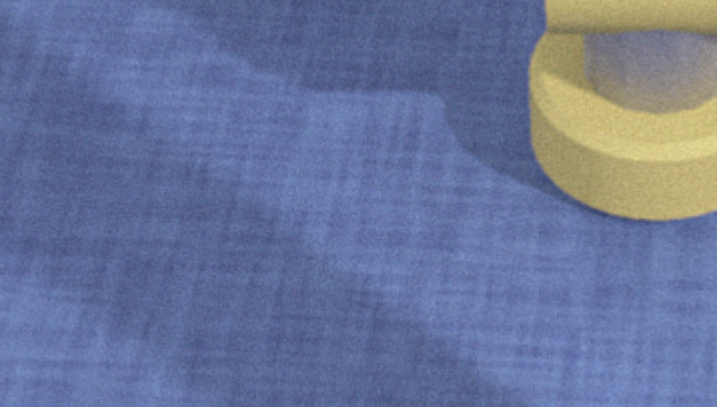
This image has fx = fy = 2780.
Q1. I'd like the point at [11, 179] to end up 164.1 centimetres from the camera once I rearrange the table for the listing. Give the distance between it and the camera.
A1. 96.9 centimetres

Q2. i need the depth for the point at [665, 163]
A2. 91 centimetres

